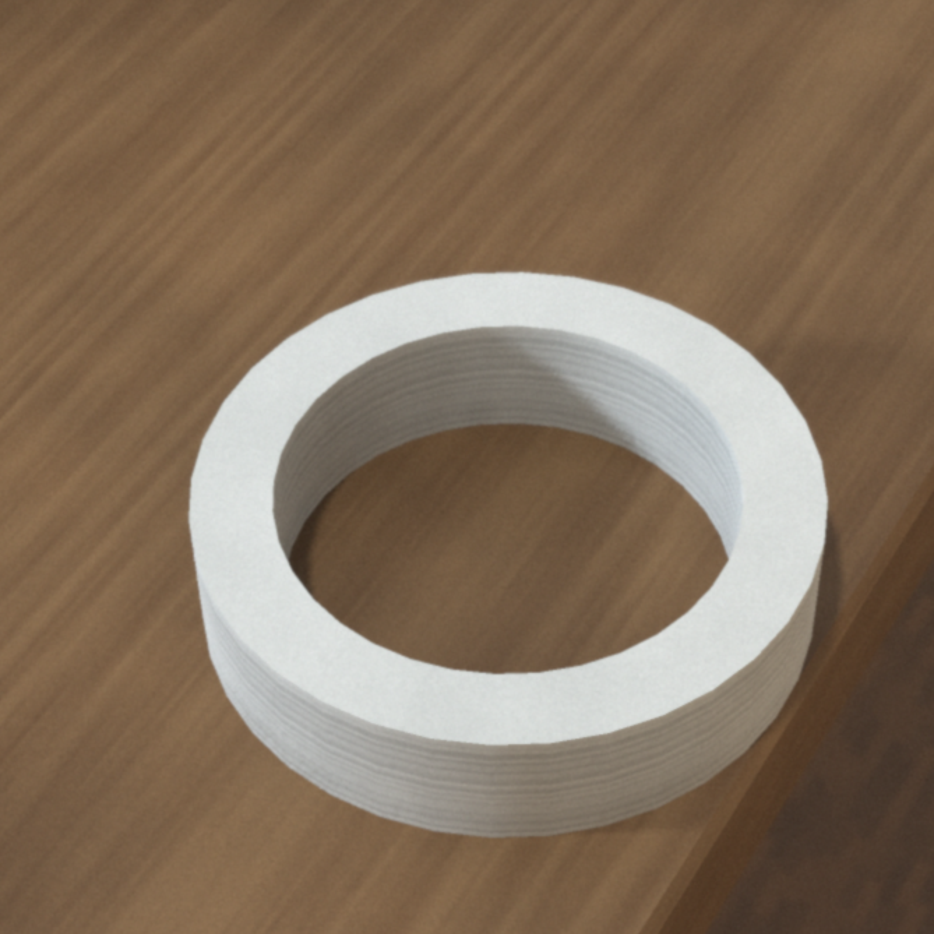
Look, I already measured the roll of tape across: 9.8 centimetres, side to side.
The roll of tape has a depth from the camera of 37.5 centimetres.
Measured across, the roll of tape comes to 9.8 centimetres.
